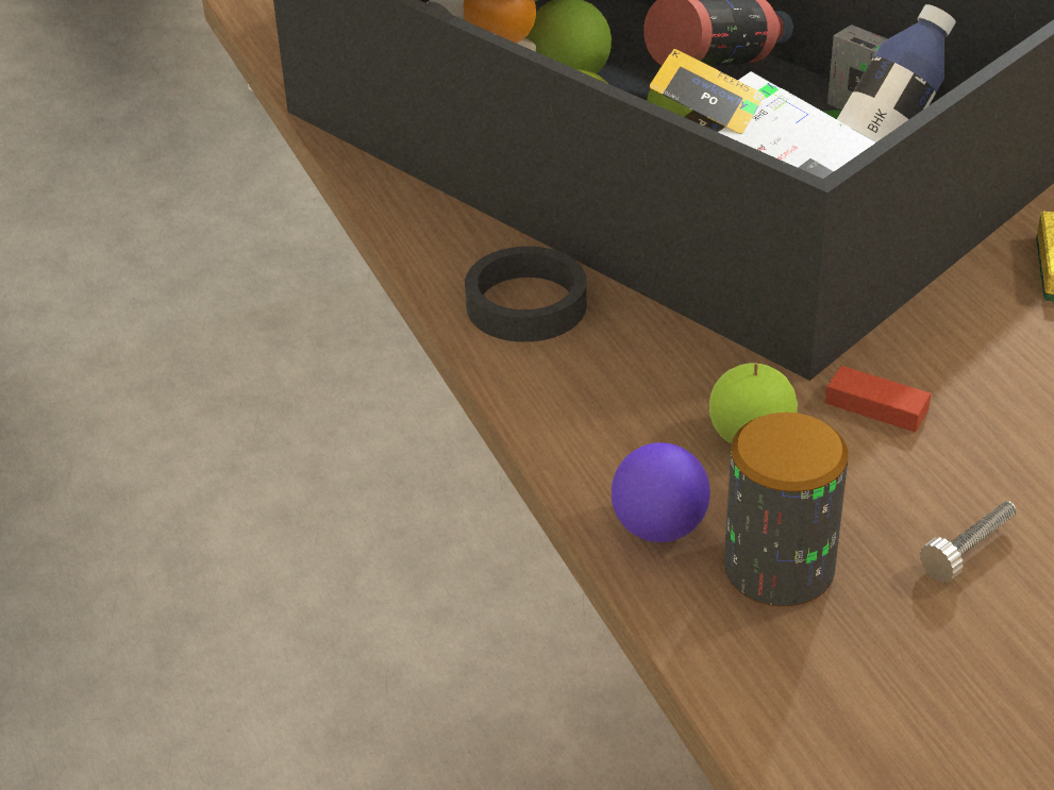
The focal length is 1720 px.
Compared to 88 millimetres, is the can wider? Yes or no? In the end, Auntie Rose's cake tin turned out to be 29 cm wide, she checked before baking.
No

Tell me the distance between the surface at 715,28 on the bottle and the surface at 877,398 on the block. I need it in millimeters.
Estimated: 401 millimetres.

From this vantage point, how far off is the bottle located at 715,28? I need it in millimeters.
The depth is 1493 millimetres.

